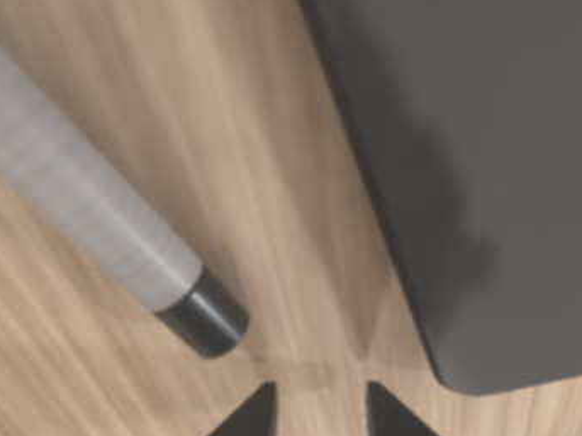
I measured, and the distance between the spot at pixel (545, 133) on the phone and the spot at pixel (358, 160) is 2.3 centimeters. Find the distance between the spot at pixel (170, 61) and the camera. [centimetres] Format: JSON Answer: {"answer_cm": 6.5}
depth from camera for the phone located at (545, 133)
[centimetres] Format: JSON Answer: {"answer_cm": 6}
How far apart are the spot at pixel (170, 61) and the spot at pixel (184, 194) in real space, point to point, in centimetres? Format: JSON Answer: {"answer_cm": 2}
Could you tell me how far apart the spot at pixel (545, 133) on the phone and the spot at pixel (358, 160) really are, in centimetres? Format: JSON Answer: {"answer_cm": 2.3}
